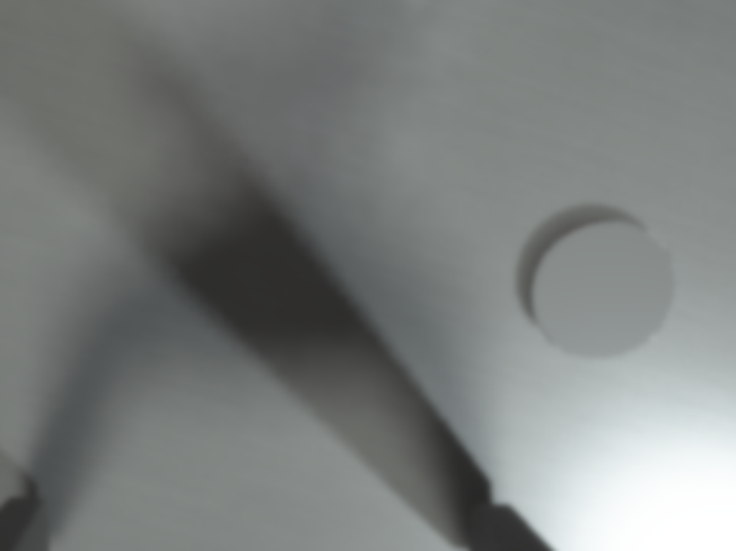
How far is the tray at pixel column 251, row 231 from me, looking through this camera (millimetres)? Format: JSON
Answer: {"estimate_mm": 110}
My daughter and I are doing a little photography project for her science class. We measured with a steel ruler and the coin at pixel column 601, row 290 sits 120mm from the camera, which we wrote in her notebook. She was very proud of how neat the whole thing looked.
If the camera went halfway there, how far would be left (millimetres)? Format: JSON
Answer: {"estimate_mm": 60}
